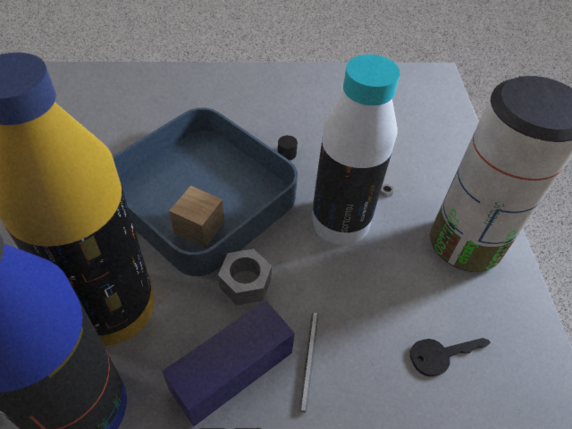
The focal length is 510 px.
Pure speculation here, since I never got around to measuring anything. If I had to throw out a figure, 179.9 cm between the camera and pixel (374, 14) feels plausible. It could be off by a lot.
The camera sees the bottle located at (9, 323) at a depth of 18.4 cm.
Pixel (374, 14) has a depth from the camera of 223.7 cm.
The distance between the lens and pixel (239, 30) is 212 cm.
